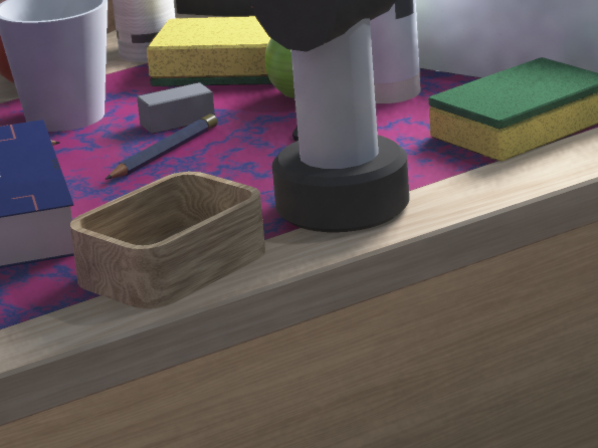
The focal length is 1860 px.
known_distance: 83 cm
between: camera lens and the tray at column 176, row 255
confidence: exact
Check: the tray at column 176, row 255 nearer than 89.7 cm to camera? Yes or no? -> yes
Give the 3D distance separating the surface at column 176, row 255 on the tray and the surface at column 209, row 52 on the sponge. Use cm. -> 29 cm
